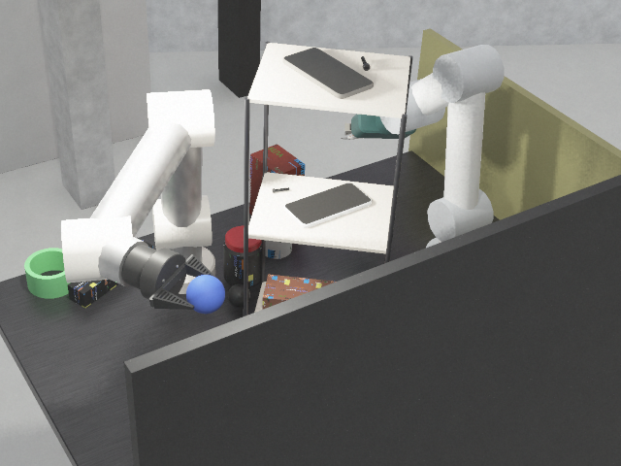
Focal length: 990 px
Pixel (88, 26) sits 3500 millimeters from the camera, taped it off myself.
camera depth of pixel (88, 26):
3500 millimeters.
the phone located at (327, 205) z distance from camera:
1912 millimeters.
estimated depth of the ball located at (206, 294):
1594 millimeters.
